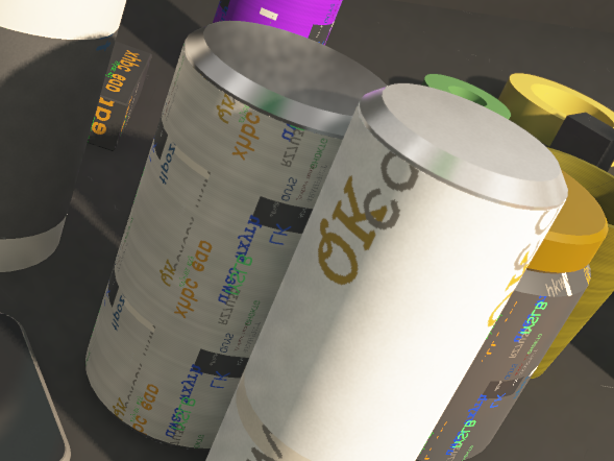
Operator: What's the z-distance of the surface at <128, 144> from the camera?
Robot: 44.5 cm.
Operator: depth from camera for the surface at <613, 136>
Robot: 65.2 cm.
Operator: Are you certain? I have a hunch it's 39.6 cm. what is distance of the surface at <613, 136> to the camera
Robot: 65.2 cm.
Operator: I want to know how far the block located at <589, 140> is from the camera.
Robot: 64.7 cm.
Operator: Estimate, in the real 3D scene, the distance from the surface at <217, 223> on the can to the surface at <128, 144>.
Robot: 22.1 cm.
